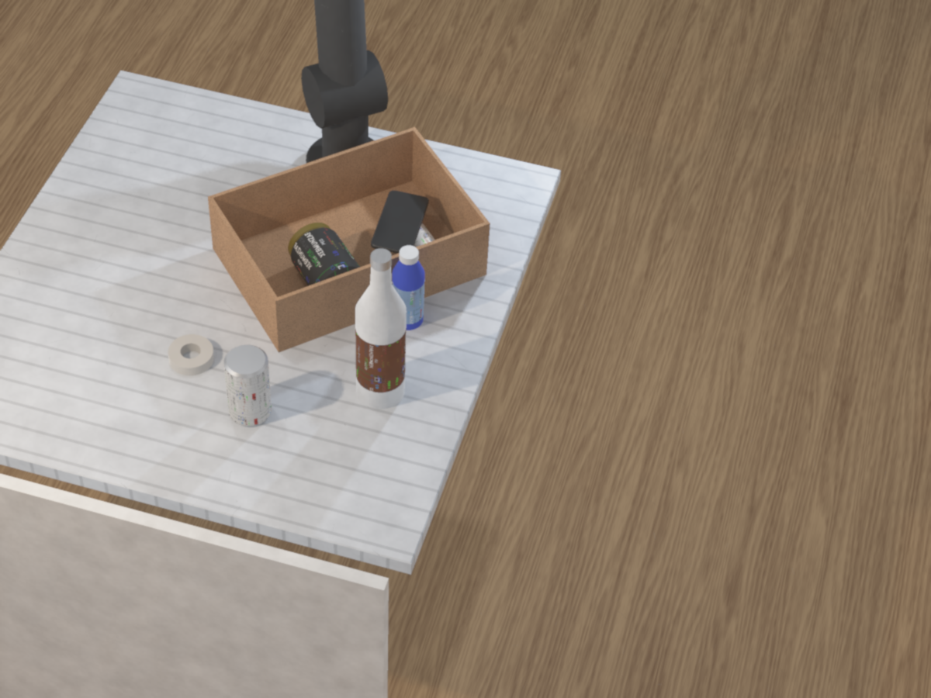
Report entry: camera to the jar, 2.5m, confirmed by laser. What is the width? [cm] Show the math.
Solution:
Depth = 250.0 cm (from the question)
Opposite edges: (297, 269), (341, 240)
Size in pixels = sqrt((341 - 297)**2 + (269 - 240)**2) = 53 px
Focal length ~ 1760 px
Physical size = depth * size in pixels / focal length = 250.0 * 53 / 1760 = 7.5 cm
